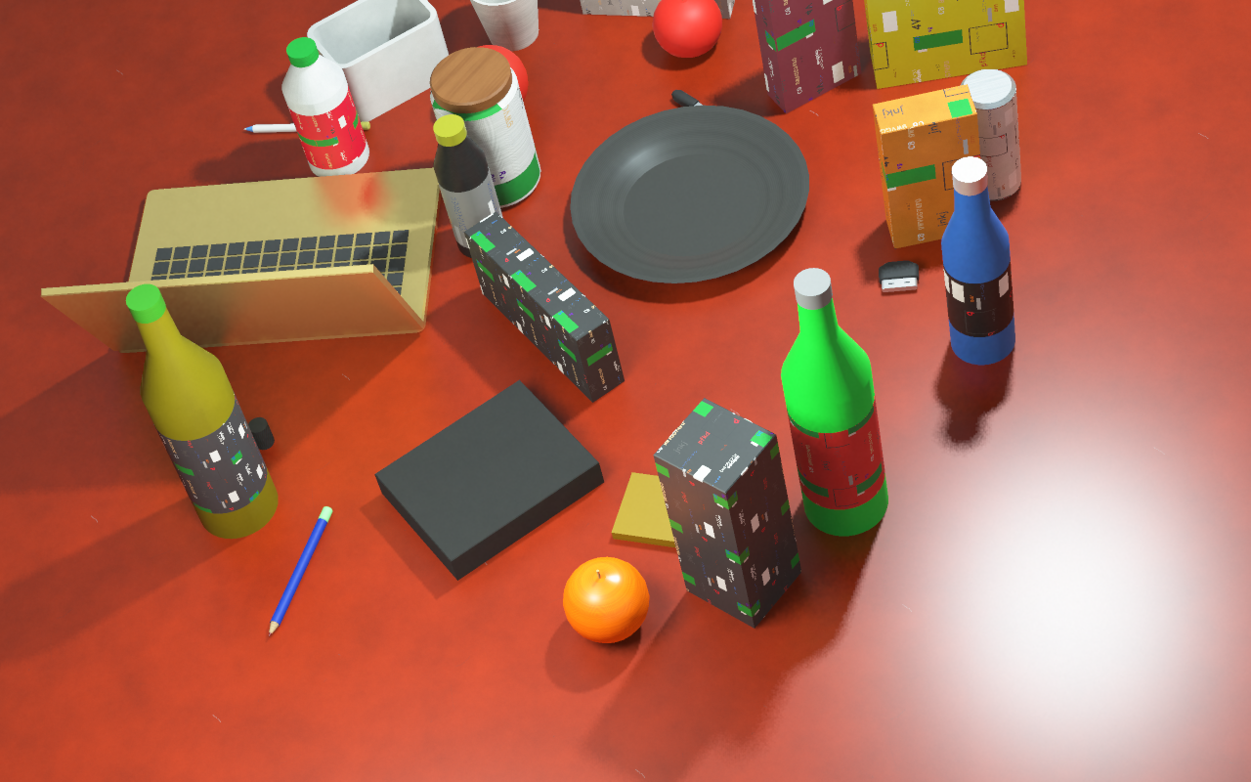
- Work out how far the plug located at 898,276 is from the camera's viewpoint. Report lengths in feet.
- about 8.1 feet
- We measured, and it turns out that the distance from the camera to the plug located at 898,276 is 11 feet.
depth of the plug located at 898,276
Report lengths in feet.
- 11 feet
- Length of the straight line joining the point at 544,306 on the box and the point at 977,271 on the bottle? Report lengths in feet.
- about 1.8 feet
